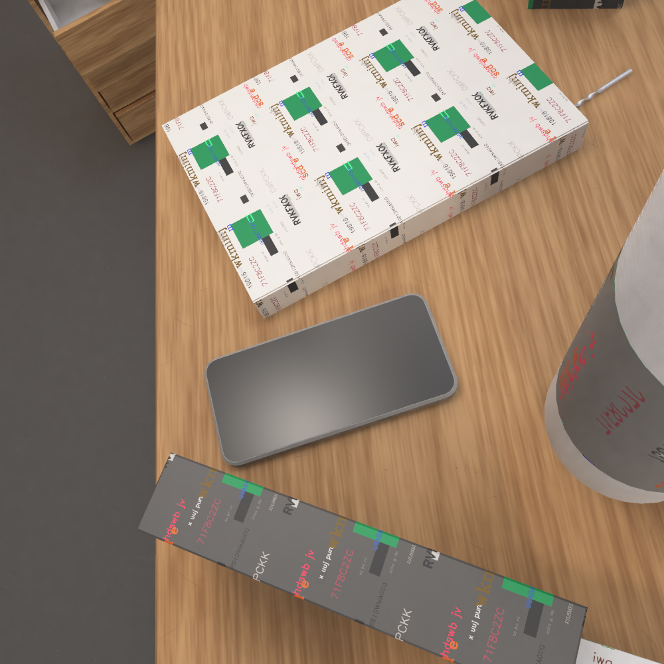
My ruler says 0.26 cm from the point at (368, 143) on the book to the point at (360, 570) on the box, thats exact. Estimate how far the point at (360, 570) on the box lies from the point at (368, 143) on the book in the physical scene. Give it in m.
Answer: That 0.26 cm doesn't fit this picture. I'd estimate 0.26 m.
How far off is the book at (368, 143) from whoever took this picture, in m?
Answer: That's 0.4 m.
